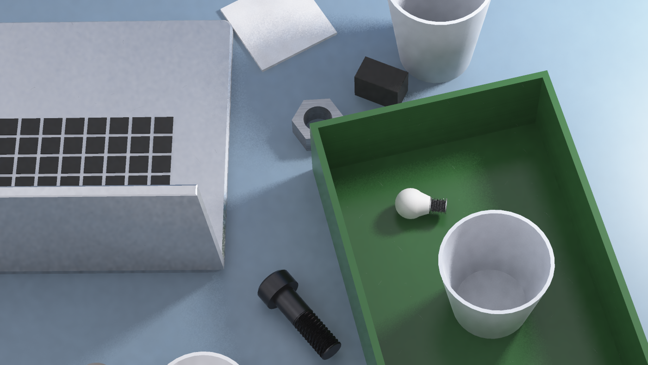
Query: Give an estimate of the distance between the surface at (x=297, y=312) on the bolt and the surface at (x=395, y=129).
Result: 0.18 m.
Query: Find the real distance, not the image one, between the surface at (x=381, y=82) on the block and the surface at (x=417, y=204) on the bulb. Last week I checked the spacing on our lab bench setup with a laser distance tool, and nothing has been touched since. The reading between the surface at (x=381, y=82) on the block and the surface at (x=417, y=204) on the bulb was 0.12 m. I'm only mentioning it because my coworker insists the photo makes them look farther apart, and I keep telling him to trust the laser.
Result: 0.12 m.
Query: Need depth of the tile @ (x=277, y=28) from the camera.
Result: 1.51 m.
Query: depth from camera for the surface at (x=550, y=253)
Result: 1.31 m.
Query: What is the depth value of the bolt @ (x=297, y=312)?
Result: 1.35 m.
